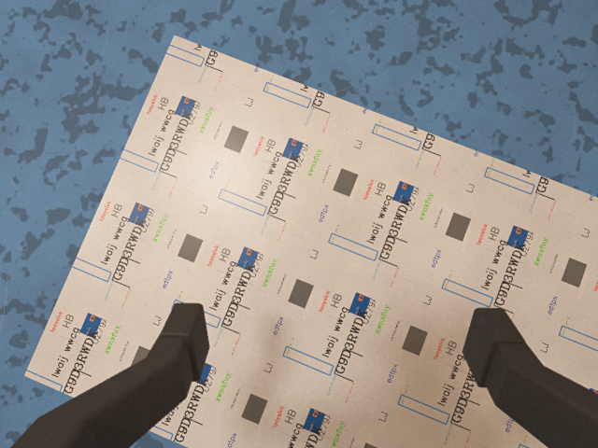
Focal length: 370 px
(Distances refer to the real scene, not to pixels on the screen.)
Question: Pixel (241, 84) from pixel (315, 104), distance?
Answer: About 44 mm, straight-line.

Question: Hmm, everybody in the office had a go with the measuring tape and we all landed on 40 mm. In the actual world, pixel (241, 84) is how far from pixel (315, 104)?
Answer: It comes to 40 mm.

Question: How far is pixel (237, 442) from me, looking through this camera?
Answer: The depth is 182 mm.

